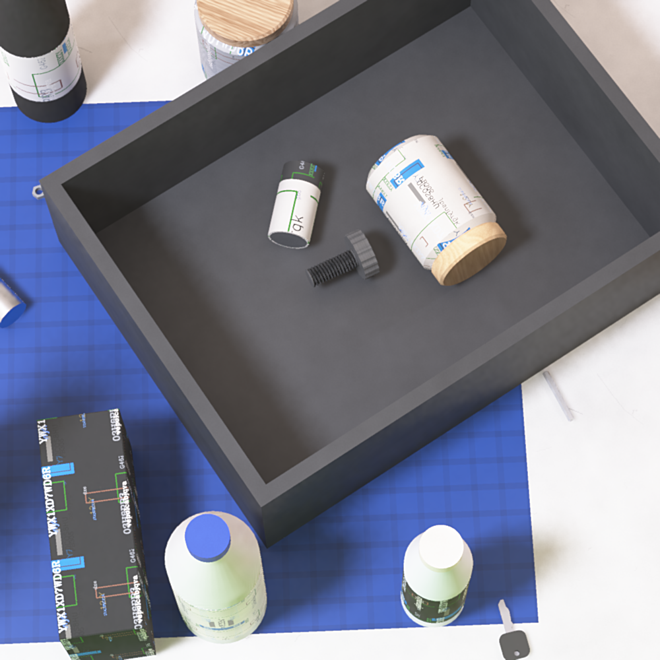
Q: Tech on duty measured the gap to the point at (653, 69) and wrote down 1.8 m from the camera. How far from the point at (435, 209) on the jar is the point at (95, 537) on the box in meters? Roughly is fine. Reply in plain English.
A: I get 0.4 m.
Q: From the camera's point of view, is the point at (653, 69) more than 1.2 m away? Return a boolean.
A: true
